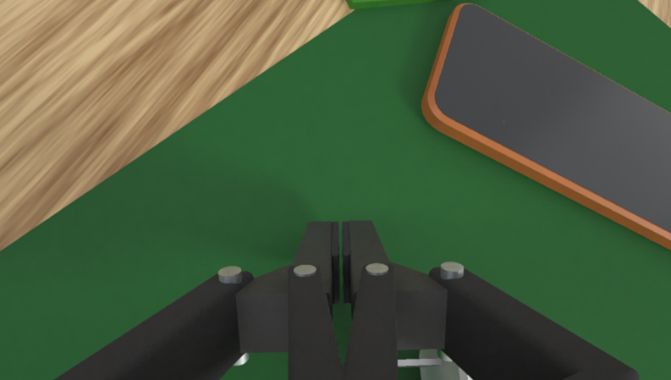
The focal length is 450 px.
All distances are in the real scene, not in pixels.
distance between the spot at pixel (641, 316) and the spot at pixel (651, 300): 10 mm
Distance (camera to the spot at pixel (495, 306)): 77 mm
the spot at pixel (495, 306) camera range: 77 mm
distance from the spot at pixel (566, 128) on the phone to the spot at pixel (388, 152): 79 mm
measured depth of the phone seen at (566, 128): 180 mm
